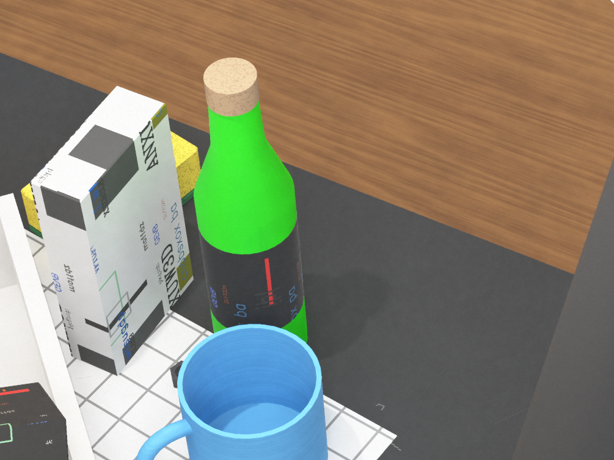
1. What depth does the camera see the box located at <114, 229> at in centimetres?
approx. 111.8 centimetres
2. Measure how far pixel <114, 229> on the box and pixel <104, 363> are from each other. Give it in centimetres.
approx. 11.1 centimetres
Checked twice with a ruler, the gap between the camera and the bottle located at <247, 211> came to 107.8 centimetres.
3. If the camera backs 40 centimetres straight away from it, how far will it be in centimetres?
147.8 centimetres
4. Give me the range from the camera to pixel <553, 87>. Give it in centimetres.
approx. 231.5 centimetres
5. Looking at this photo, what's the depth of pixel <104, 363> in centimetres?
approx. 118.6 centimetres
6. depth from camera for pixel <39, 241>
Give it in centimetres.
approx. 127.3 centimetres
